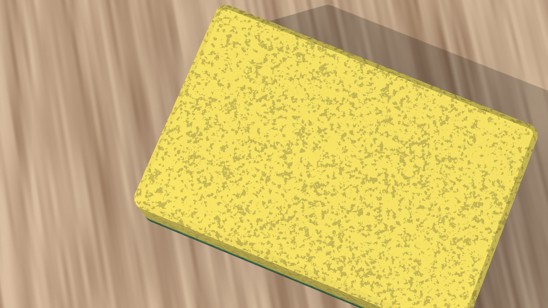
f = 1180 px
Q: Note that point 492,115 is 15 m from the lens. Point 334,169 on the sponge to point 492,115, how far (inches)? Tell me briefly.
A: They're about 2.1 inches apart.
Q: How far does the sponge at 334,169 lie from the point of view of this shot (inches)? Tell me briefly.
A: Looks like 14.5 inches.
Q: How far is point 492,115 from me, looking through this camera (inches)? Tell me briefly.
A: That 15 m doesn't fit this picture. I'd estimate 14.6 inches.
